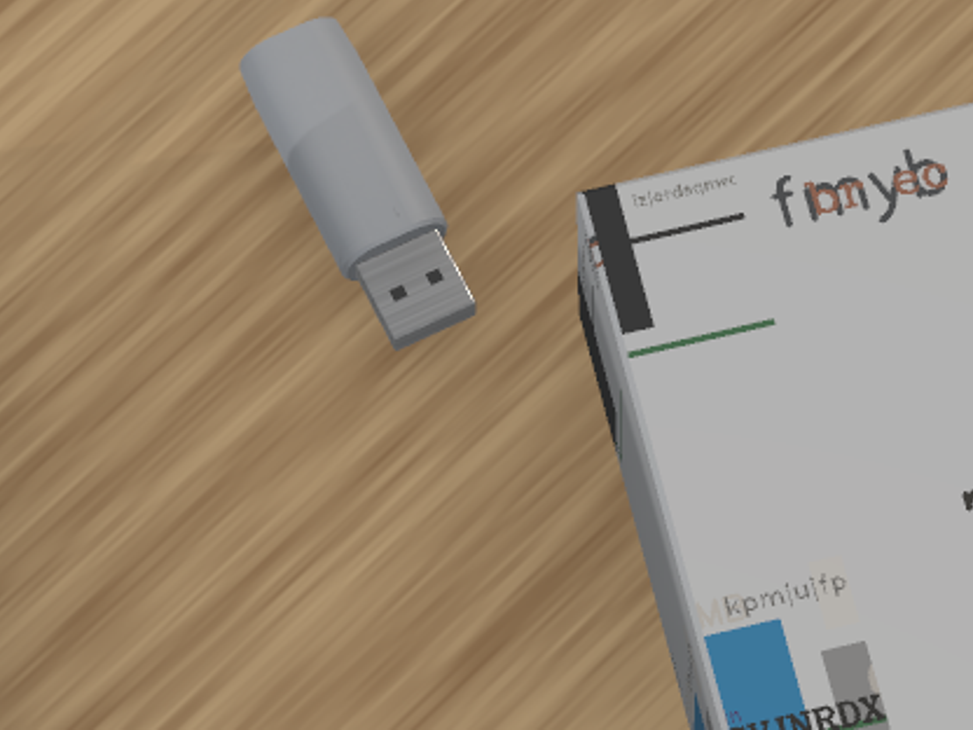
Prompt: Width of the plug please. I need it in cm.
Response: 1.5 cm

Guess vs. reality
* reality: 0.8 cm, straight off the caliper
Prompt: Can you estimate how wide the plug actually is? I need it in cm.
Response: 0.8 cm

